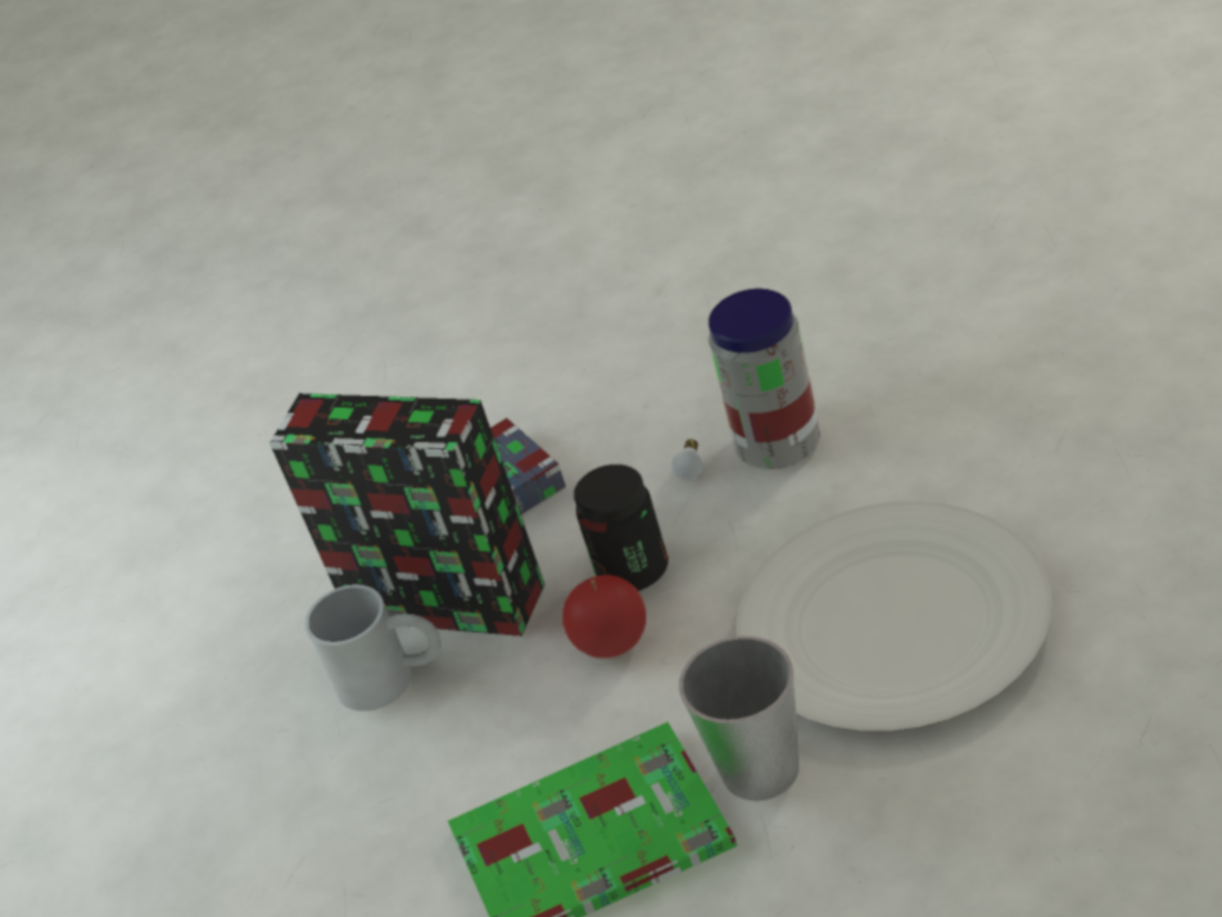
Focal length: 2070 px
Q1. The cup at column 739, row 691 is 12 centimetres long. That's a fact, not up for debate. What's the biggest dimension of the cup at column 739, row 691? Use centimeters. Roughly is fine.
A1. 12

